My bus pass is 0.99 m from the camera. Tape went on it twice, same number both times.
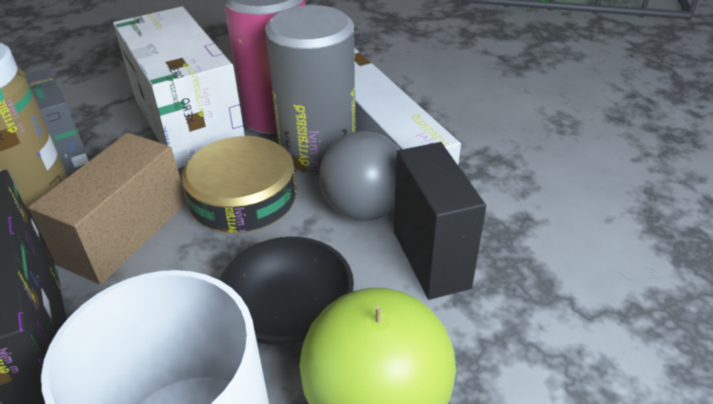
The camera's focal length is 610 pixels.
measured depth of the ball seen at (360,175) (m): 0.42
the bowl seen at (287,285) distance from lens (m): 0.41
